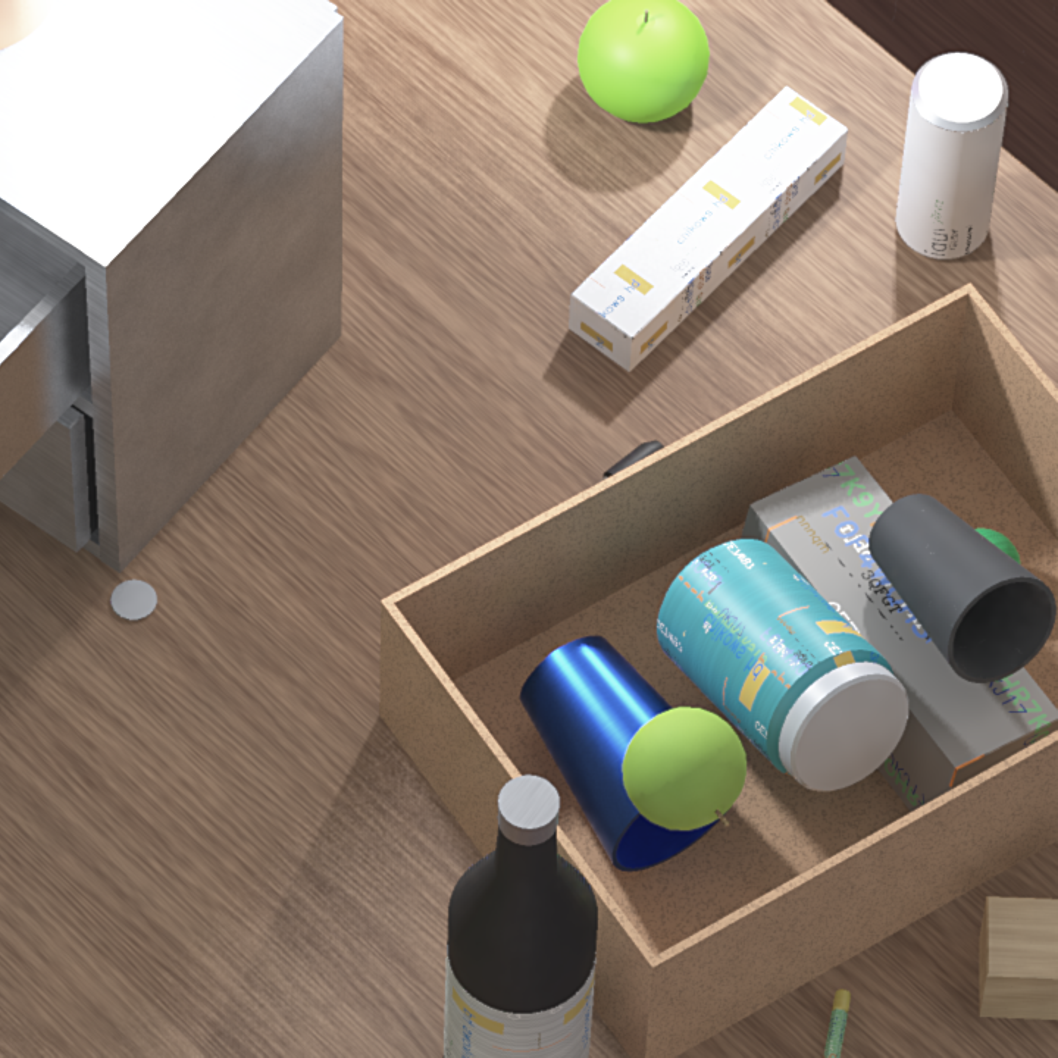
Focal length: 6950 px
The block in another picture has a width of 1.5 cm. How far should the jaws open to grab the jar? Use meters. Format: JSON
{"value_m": 0.08}
